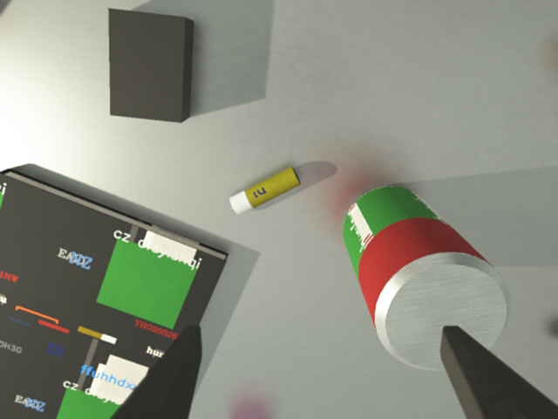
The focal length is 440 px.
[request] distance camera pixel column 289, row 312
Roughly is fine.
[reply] 35 centimeters
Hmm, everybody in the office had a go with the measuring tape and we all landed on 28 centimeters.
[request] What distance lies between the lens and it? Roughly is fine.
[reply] 28 centimeters
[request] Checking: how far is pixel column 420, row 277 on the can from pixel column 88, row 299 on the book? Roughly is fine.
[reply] 20 centimeters
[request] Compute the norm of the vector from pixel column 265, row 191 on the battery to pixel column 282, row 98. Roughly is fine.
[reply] 5 centimeters
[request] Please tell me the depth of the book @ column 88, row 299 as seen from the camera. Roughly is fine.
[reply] 26 centimeters
